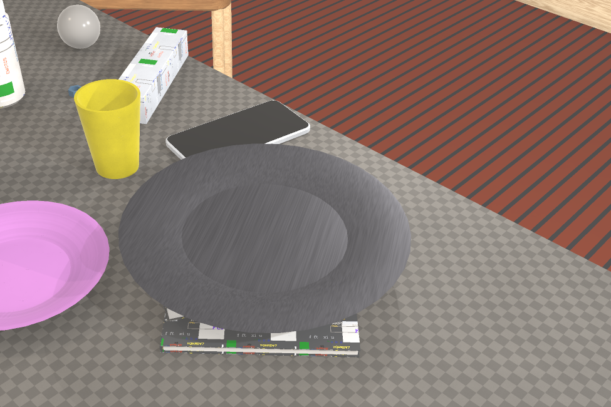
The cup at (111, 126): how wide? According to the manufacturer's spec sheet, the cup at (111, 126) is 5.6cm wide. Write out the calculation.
Actual size = 5.6 cm (as stated)
There's nothing to calculate: the width is 5.6 cm.
